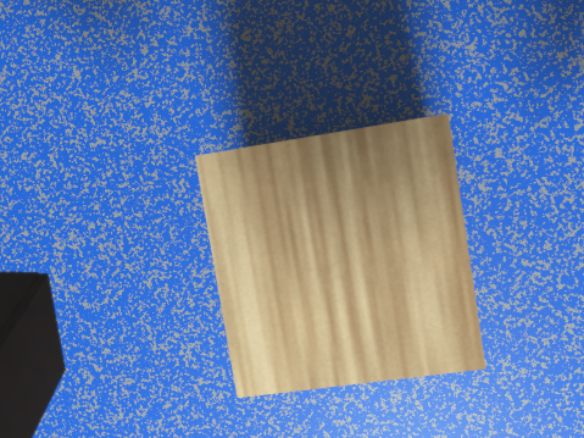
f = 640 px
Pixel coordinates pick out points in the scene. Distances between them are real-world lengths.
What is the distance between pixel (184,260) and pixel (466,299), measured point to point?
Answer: 10 centimetres
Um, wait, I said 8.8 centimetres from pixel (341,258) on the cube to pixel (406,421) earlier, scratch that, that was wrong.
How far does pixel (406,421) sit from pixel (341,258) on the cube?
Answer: 8.7 centimetres
